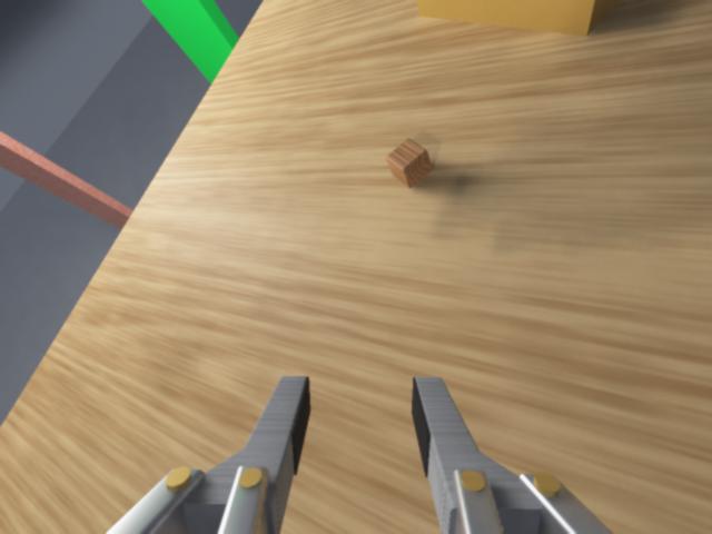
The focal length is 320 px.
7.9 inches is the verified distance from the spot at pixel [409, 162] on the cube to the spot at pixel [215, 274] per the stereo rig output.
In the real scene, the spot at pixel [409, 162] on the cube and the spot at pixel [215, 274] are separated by 7.9 inches, point to point.
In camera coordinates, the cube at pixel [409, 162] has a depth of 9.2 inches.
